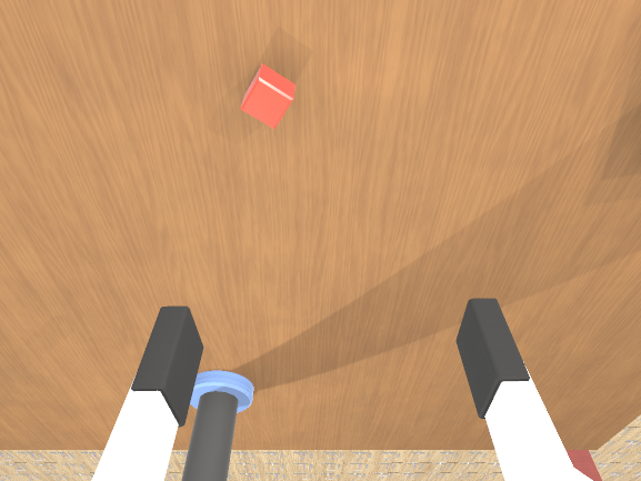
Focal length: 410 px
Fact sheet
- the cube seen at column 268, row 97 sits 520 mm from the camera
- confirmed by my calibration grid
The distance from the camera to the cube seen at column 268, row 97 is 520 mm.
